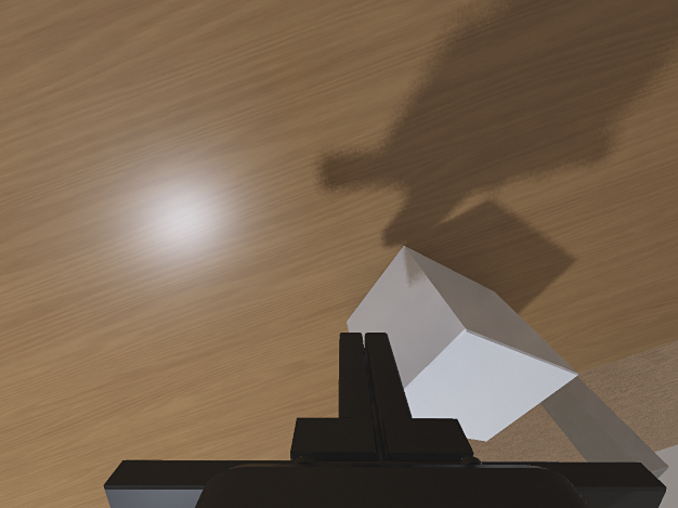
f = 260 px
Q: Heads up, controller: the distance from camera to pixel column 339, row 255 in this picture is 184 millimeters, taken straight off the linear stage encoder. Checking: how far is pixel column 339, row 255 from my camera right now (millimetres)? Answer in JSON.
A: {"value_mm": 184}
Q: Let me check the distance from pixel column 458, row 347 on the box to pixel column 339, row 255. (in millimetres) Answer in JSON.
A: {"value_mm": 93}
